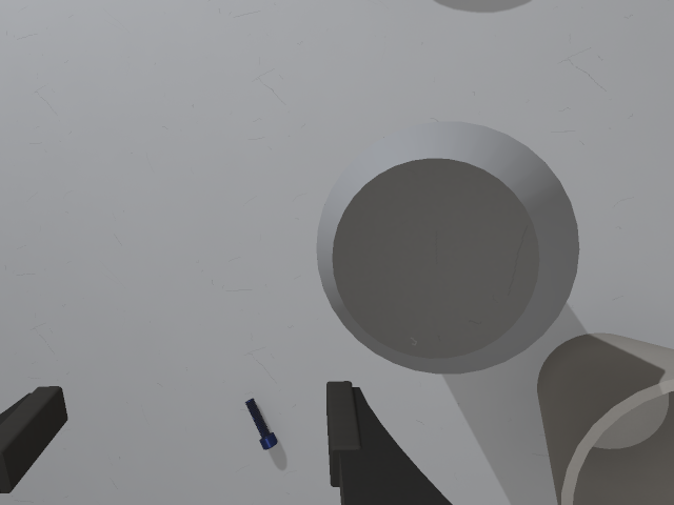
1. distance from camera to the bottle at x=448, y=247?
~7 cm
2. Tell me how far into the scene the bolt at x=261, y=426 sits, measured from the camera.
~26.7 cm
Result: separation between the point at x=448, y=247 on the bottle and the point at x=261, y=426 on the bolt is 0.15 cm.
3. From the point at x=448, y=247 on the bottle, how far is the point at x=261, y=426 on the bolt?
Roughly 23 cm. The 0.15 cm figure must have the wrong number or unit.
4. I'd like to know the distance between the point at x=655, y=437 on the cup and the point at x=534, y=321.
~16.7 cm
